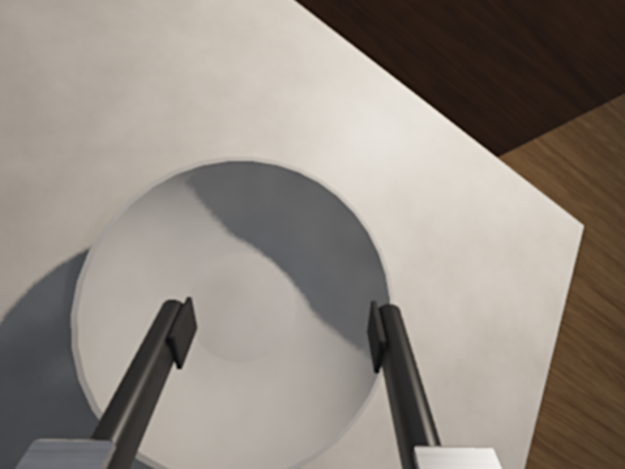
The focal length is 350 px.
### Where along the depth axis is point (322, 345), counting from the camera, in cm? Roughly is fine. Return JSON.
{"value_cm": 27}

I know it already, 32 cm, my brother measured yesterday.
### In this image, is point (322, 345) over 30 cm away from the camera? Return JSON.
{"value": true}

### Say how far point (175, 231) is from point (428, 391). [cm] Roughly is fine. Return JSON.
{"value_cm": 29}

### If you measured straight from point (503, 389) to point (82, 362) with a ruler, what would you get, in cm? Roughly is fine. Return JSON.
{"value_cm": 40}

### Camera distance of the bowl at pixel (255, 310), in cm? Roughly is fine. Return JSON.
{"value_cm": 32}

